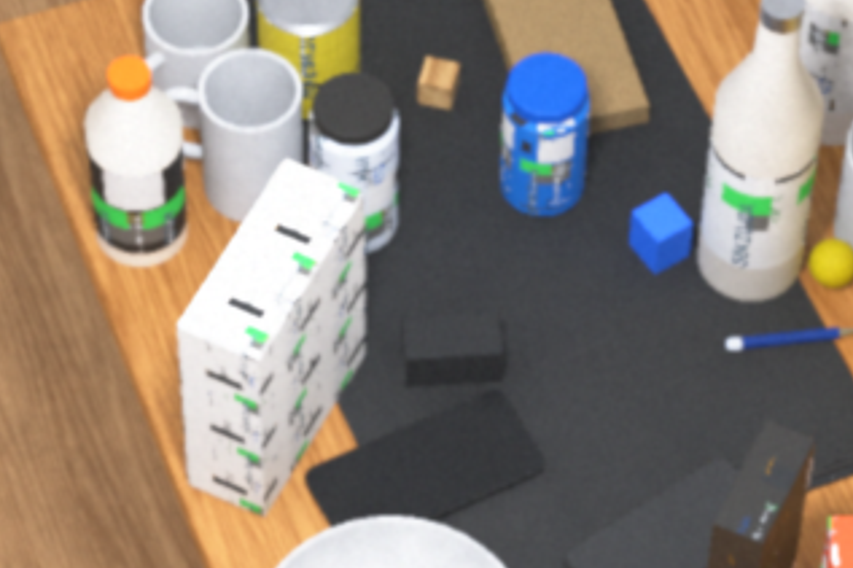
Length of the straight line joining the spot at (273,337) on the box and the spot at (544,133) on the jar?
0.32 m
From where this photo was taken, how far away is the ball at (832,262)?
3.08 m
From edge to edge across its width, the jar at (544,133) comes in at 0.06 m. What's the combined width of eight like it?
0.48 m
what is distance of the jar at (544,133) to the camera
3.14 m
